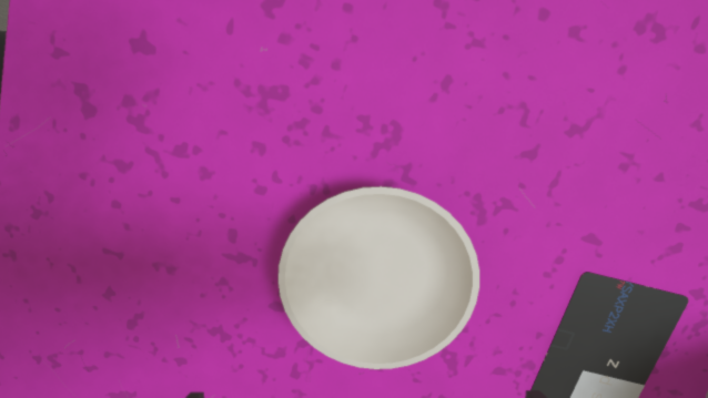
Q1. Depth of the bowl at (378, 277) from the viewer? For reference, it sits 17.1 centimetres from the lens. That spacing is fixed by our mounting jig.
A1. 17.1 centimetres

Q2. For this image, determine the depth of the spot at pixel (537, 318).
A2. 17.7 centimetres

